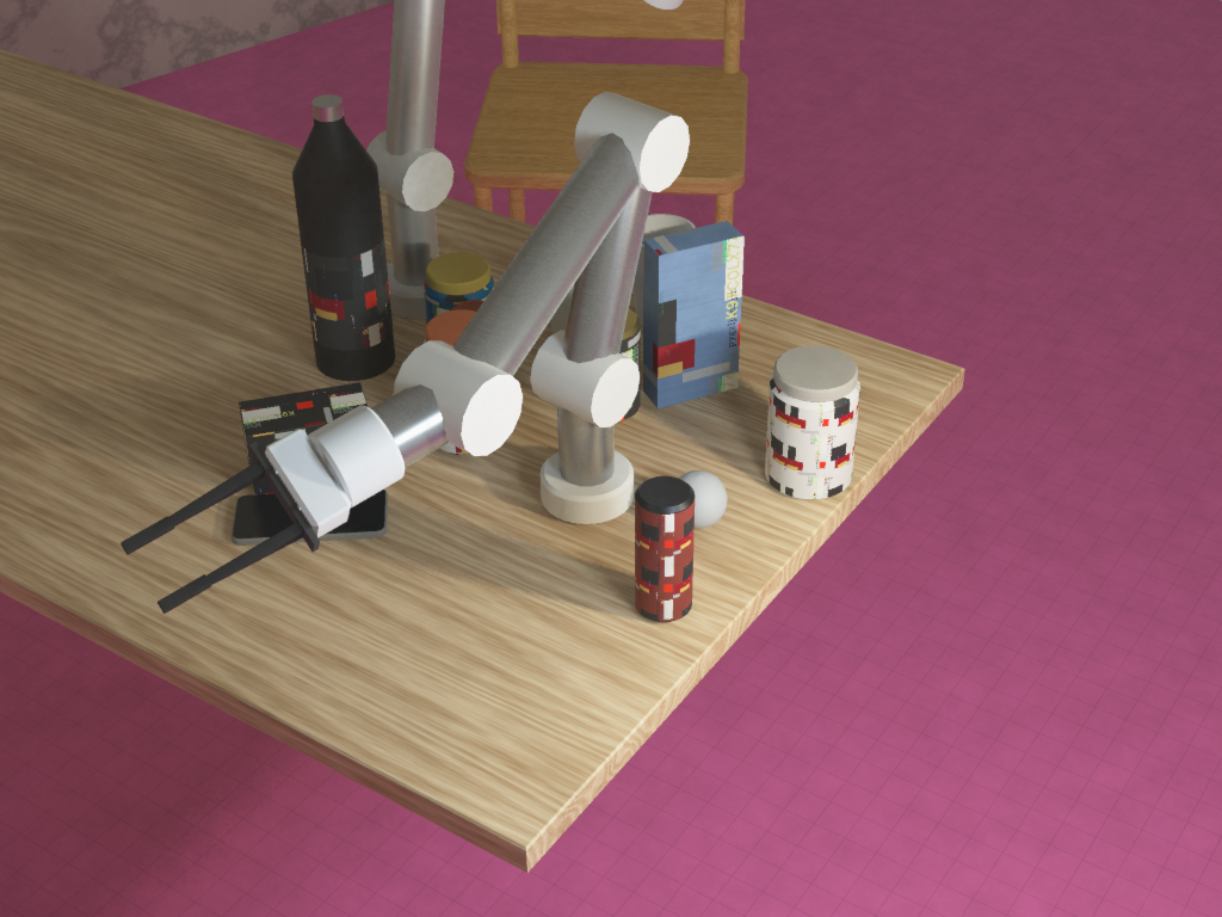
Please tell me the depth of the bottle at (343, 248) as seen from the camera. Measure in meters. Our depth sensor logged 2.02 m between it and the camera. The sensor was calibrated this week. 2.02
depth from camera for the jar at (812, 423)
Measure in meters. 1.87
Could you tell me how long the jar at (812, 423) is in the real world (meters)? 0.17
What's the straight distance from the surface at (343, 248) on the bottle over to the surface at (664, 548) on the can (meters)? 0.57
